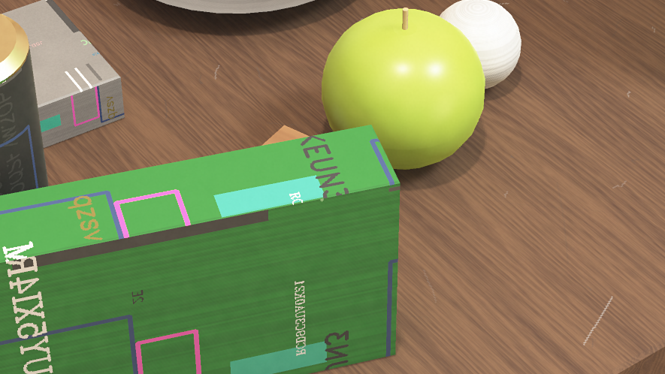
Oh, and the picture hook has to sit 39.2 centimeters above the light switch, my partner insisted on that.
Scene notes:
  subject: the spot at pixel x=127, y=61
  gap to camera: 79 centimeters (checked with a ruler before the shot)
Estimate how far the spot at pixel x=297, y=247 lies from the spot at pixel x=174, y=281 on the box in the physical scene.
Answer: Around 4.2 centimeters
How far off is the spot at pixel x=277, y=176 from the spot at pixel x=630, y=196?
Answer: Around 17.8 centimeters
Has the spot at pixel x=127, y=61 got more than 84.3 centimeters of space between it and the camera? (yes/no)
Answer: No
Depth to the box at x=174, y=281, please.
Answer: Around 60.6 centimeters
